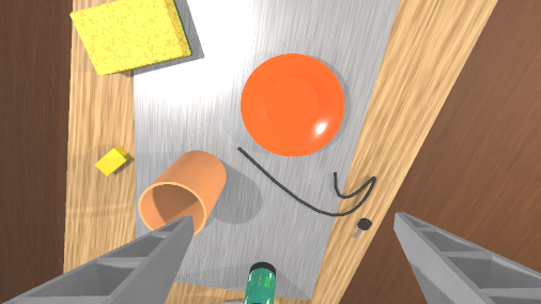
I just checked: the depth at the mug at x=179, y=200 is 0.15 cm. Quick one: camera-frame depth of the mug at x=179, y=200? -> About 41.3 cm, going by the photo. Is 0.15 cm a typo?
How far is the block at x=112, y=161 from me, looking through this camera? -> 41.9 cm
